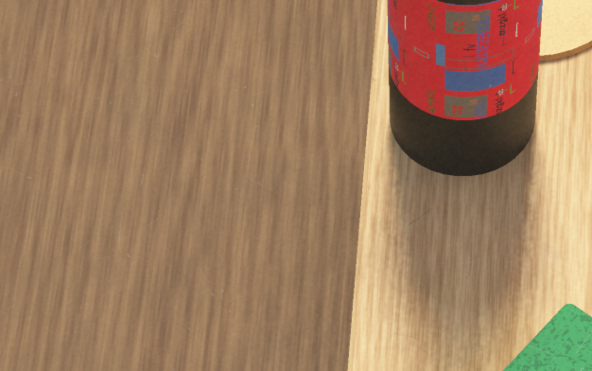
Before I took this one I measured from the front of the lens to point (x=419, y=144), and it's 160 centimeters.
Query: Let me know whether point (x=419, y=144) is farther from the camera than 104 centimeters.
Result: Yes.
